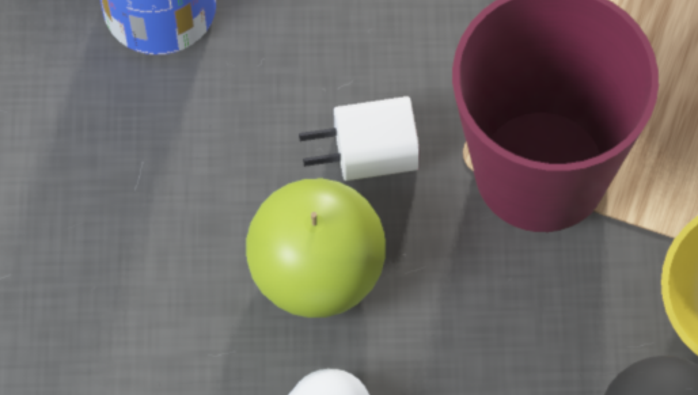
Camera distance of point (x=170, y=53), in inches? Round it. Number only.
46
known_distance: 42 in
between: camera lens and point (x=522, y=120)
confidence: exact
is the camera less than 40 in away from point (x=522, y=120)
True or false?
false
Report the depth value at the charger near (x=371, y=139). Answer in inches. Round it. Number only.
41
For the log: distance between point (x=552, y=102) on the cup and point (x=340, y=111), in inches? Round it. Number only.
4
